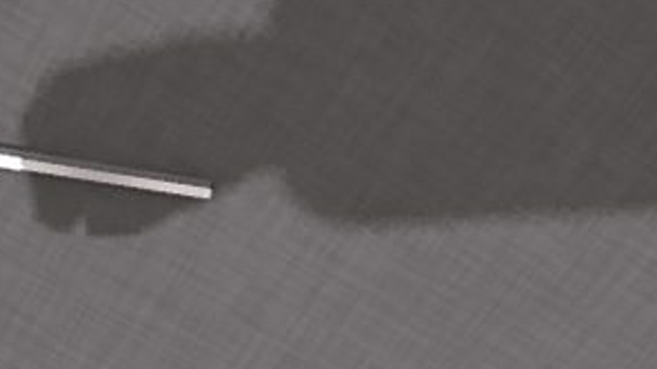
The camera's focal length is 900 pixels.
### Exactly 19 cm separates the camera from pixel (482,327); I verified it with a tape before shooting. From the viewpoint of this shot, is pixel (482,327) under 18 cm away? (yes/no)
no

